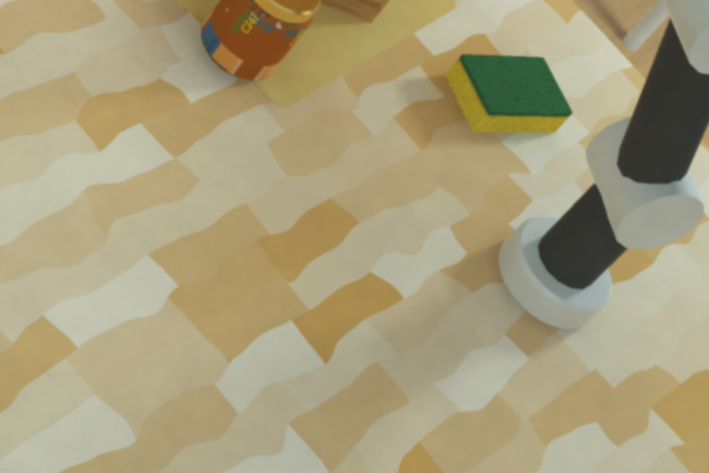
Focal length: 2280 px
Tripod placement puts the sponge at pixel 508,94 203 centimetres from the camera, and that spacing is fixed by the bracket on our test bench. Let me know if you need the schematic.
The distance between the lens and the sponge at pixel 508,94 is 203 centimetres.
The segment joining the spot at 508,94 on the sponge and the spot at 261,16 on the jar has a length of 29 centimetres.
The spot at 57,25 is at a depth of 182 centimetres.
